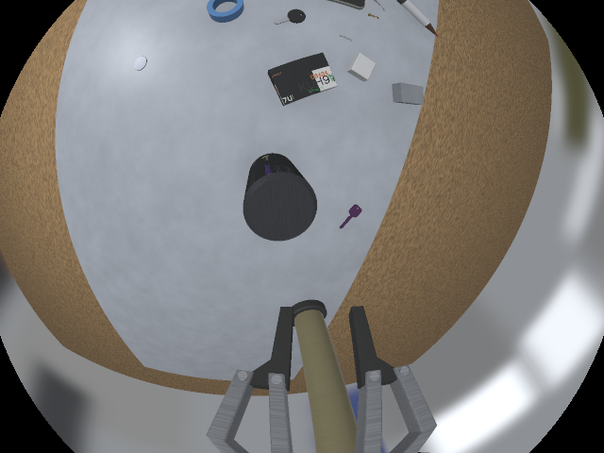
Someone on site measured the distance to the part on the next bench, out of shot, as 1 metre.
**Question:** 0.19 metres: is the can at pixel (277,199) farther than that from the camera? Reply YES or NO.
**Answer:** NO.

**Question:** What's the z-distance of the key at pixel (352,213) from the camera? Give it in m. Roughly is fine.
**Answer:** About 0.33 metres.

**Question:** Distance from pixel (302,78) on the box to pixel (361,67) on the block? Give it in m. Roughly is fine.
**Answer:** About 0.09 metres.

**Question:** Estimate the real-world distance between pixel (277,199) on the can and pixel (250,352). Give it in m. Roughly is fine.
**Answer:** About 0.54 metres.

